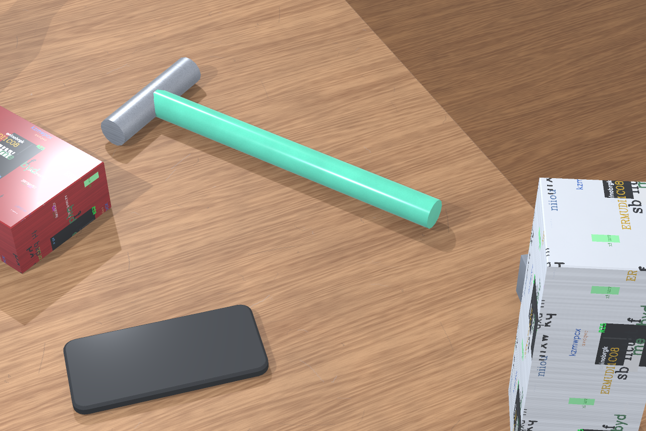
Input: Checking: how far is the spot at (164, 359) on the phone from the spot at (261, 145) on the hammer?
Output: Looks like 0.235 metres.
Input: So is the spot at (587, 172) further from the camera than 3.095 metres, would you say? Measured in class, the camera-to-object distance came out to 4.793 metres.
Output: Yes
